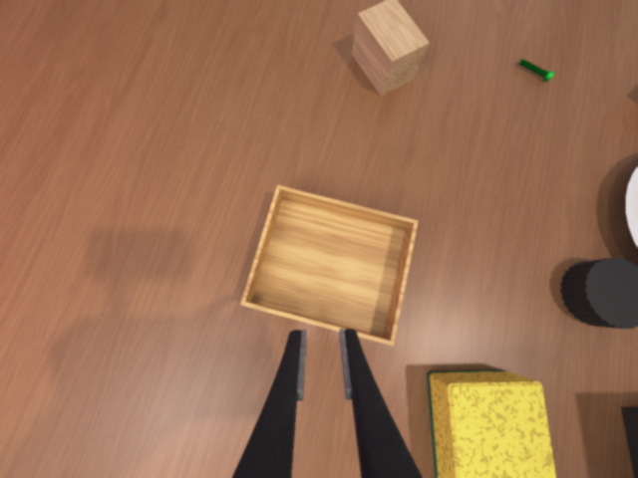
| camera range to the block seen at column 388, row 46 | 10 inches. |
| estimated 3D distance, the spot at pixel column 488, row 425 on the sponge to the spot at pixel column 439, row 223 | 6 inches. |
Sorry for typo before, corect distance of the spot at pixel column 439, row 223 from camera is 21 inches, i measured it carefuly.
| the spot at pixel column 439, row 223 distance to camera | 21 inches. |
